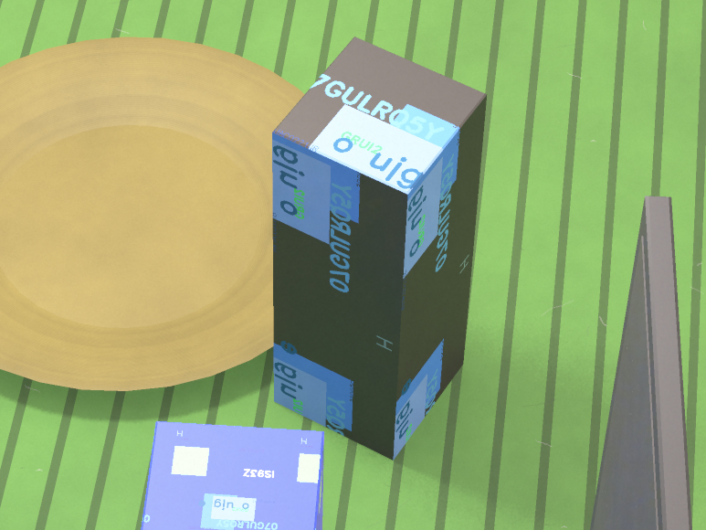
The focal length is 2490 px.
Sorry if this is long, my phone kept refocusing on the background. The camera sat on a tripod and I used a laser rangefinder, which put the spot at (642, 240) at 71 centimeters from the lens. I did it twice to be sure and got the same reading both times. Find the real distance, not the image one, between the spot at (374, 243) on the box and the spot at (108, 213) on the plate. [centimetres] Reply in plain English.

The distance from the spot at (374, 243) on the box to the spot at (108, 213) on the plate is 24.1 centimeters.

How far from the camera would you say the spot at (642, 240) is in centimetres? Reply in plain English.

The spot at (642, 240) sits 71 centimeters from the camera.

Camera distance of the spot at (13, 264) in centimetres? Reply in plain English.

In camera coordinates, the spot at (13, 264) has a depth of 124.1 centimeters.

